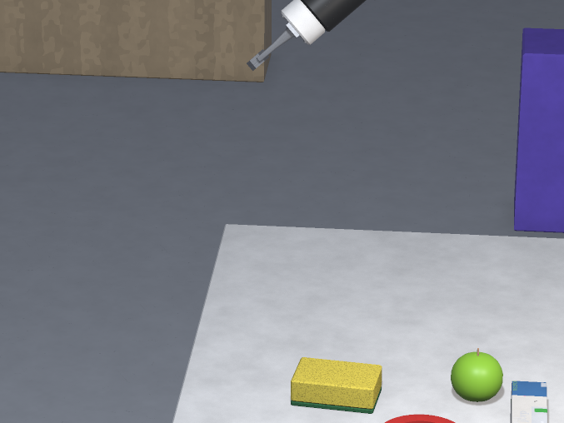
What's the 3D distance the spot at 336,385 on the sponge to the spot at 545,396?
roughly 0.26 meters
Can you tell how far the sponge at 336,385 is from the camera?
roughly 3.13 meters
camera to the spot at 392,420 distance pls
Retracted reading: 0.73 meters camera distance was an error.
roughly 3.07 meters
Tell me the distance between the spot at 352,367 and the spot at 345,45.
roughly 3.36 meters
